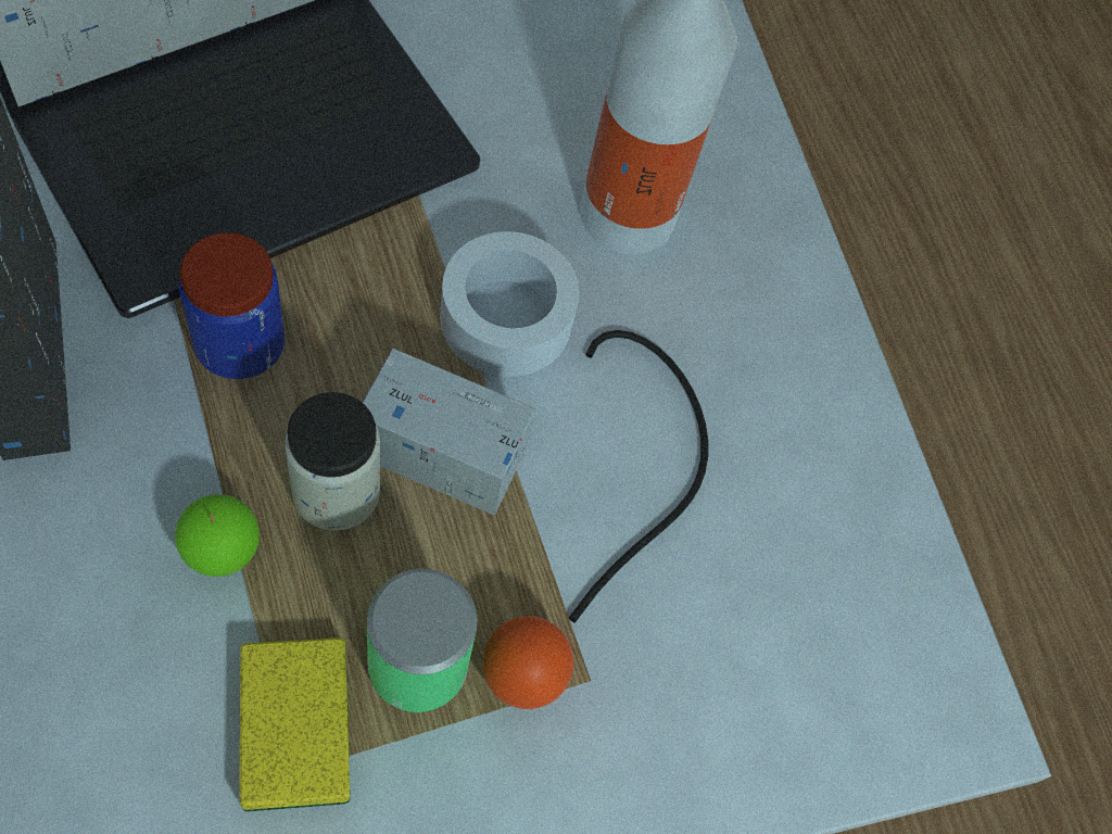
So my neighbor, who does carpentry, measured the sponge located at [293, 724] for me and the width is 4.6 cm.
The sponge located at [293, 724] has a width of 4.6 cm.
